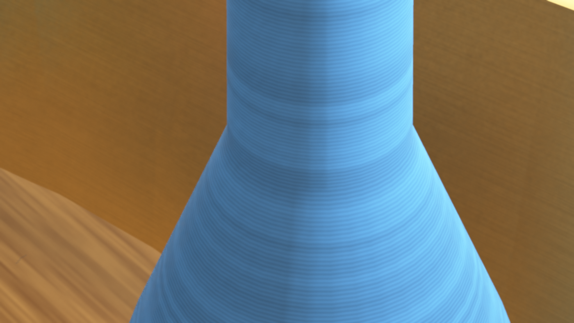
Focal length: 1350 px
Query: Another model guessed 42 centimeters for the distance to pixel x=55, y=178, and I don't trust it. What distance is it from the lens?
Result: 52 centimeters.
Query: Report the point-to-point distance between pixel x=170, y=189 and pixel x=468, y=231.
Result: 13 centimeters.
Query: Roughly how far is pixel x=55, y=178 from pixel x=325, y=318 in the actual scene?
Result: 30 centimeters.
